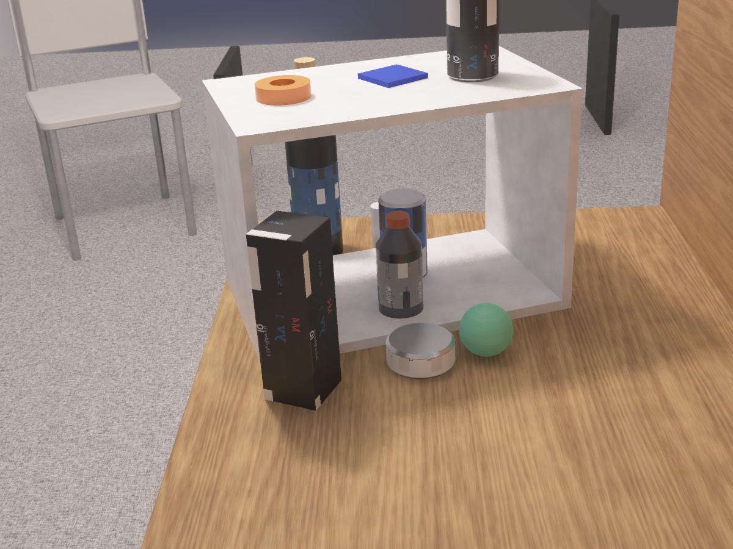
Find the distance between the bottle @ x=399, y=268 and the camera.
roughly 124.6 cm
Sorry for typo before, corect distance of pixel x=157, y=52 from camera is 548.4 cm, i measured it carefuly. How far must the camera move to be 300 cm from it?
248.4 cm
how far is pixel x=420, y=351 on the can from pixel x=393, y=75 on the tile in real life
roughly 34.9 cm
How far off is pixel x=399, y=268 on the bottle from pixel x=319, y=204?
roughly 23.7 cm
